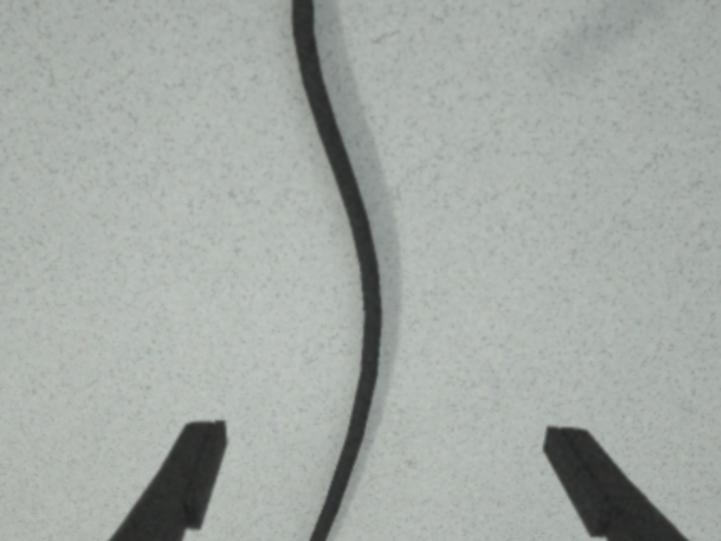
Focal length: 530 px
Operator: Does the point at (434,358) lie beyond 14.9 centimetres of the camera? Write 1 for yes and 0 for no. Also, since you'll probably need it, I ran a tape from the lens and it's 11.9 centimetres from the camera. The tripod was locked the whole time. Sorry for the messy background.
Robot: 0
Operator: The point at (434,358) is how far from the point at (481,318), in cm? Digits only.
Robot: 1.4
